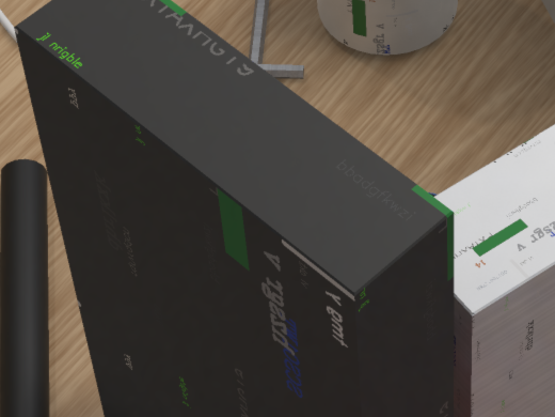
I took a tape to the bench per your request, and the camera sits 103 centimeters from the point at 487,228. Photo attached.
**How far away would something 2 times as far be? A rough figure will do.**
206 centimeters

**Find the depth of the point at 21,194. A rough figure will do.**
roughly 133 centimeters

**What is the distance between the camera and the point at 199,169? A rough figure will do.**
roughly 93 centimeters

